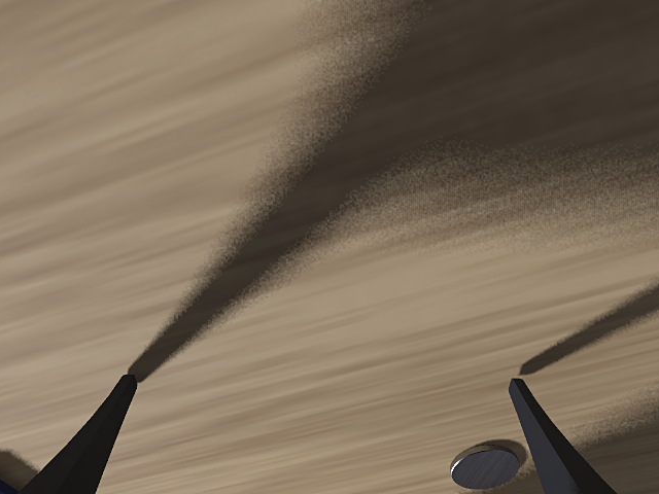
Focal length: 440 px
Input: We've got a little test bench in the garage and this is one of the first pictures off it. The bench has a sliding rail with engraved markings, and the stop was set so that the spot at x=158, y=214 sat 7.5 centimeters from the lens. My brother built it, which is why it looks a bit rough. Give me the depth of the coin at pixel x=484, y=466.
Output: 11.3 centimeters.
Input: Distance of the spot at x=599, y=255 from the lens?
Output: 8.1 centimeters.
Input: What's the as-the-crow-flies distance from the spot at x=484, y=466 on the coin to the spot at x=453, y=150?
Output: 8.7 centimeters.
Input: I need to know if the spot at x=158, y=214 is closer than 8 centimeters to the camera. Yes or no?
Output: Yes.
